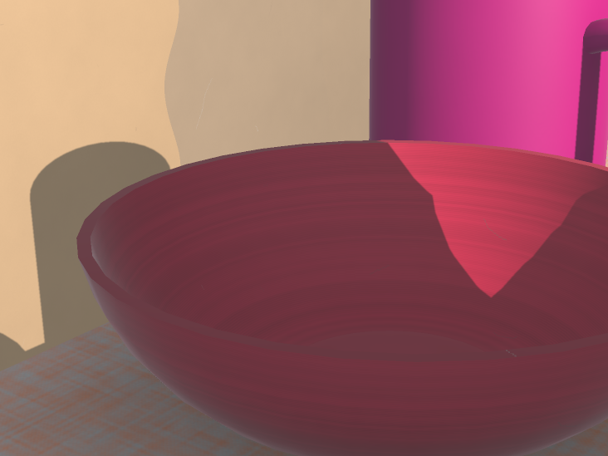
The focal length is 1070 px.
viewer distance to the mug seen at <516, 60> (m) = 0.327
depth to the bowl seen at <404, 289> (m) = 0.301
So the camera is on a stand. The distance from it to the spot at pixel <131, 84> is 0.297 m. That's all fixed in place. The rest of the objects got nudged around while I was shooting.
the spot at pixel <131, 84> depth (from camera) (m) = 0.297
